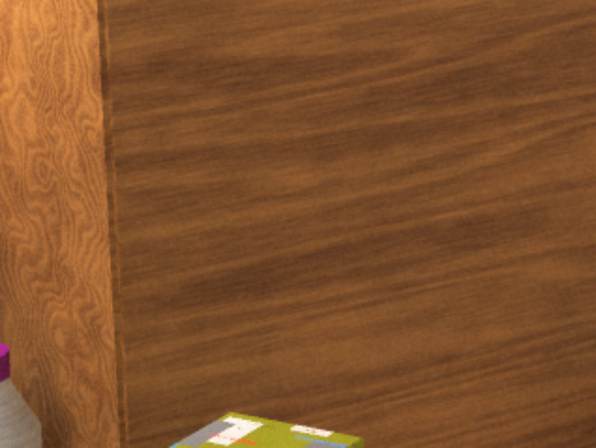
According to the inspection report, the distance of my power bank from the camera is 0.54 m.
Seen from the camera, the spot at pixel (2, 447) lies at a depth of 1.3 m.
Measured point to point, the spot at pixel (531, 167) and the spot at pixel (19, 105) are 0.3 m apart.
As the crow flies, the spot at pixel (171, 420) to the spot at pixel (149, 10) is 0.2 m.
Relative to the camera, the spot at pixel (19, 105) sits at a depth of 1.3 m.
